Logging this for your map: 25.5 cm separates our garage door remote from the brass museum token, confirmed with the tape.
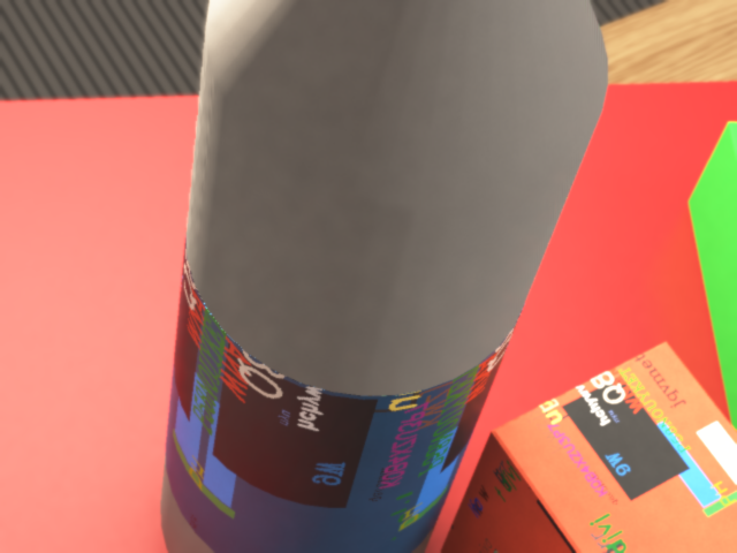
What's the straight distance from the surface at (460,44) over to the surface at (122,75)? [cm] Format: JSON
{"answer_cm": 209.8}
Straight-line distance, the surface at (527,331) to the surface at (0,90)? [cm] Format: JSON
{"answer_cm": 183.3}
